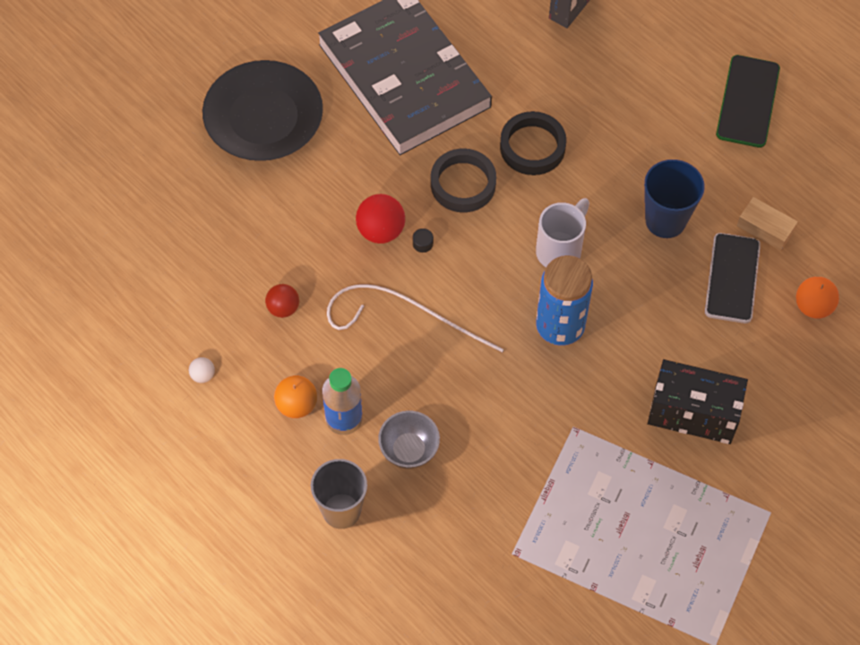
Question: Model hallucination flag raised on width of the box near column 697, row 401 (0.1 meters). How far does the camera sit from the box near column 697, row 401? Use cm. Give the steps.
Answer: Real size: about 12.2 cm
Edge pixels: (654, 391), (741, 412)
Apparent size = sqrt((741 - 654)^2 + (412 - 391)^2) = 89 px
Focal length: about 1770 px
Distance from the camera = focal length * real size / apparent size = 1770 * 12.2 / 89 = 242.6 cm
